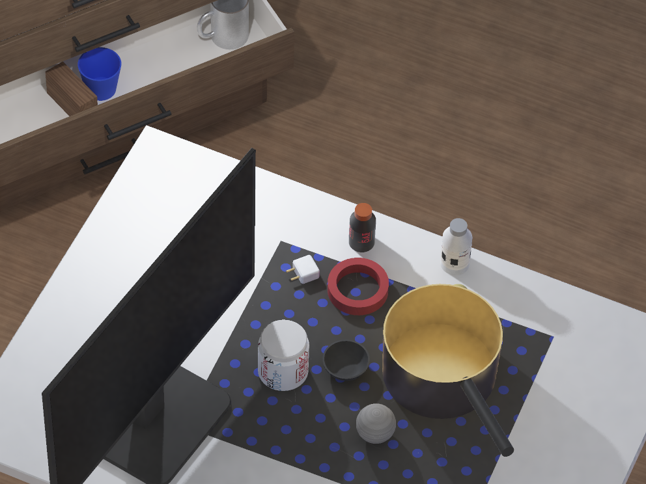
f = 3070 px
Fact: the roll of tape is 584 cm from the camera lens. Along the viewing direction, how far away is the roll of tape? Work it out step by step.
Distance from the camera ≈ 584.0 cm, as given
Answer: 584.0 cm
